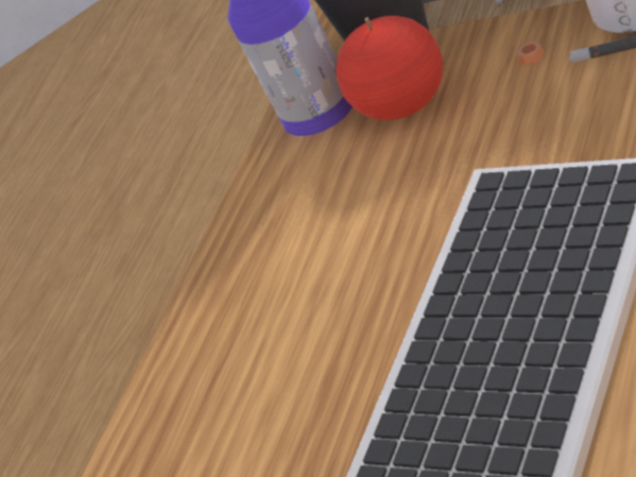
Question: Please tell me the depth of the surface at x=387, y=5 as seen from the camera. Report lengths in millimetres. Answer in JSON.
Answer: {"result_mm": 1071}

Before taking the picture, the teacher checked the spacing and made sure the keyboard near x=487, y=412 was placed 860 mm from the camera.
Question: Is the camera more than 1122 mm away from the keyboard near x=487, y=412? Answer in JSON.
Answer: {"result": false}

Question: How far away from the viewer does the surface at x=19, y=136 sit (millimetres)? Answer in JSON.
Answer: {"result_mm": 3509}

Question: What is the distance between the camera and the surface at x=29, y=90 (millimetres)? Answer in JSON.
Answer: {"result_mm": 3683}

